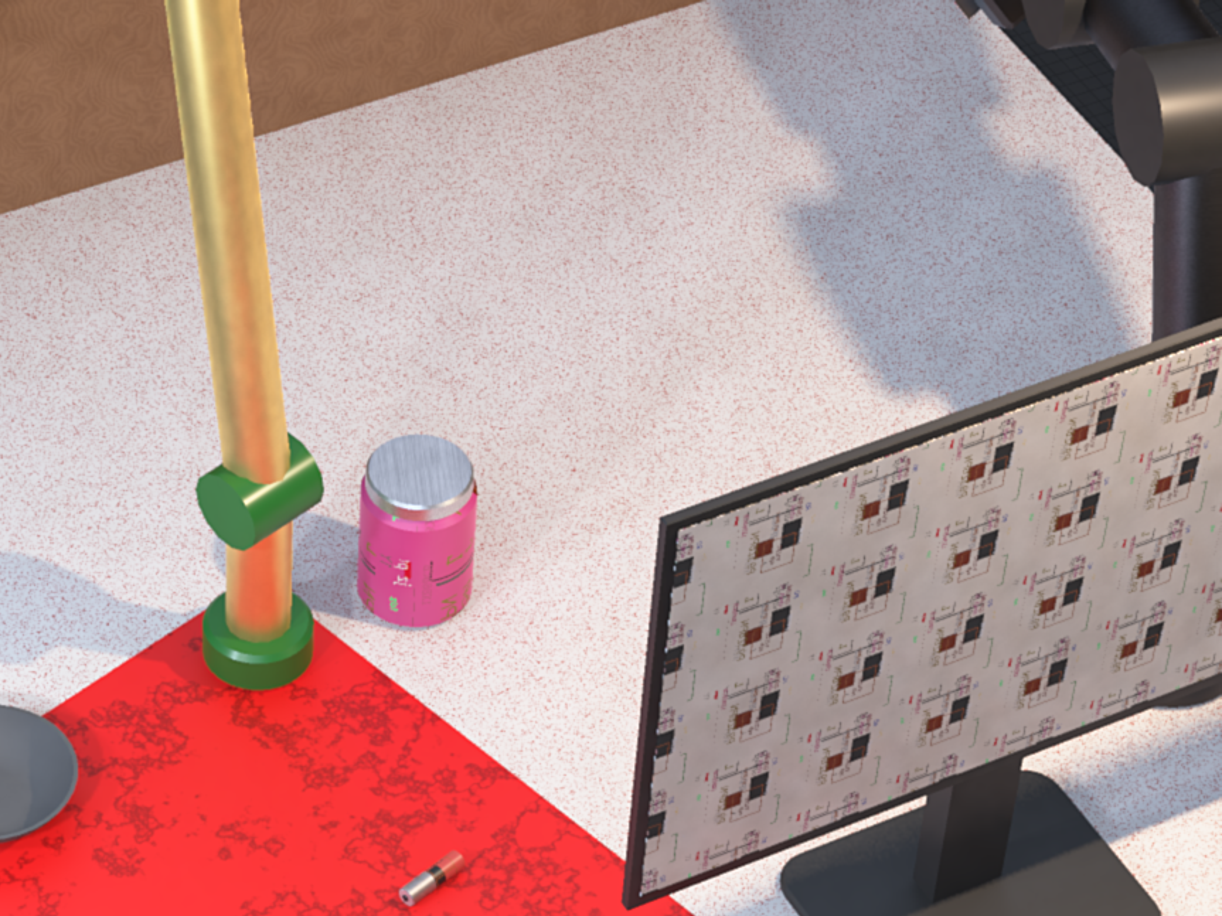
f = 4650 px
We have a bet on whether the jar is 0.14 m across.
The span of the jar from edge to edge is 0.08 m.
